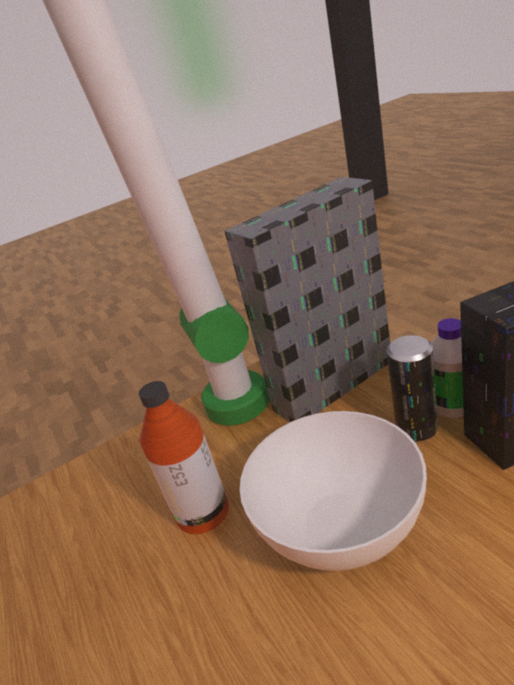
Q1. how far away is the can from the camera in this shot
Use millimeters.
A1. 625

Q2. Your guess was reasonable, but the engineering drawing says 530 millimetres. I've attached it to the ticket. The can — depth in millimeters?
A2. 530

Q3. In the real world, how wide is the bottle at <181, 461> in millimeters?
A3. 56

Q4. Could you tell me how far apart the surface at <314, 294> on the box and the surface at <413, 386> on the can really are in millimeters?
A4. 145

